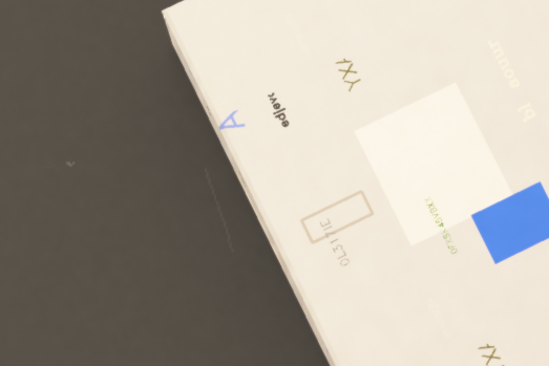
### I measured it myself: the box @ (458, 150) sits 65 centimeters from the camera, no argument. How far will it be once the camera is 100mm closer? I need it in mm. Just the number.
550

